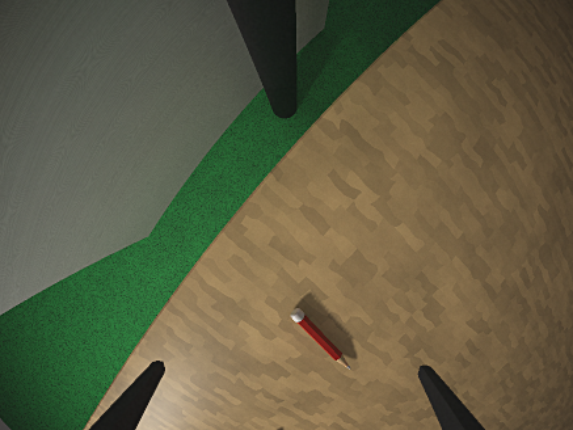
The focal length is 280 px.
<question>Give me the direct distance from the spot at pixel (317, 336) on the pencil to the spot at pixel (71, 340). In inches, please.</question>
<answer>67.6</answer>
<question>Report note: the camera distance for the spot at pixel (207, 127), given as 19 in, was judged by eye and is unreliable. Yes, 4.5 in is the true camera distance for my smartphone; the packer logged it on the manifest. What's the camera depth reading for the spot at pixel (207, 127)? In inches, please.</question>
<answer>32.6</answer>
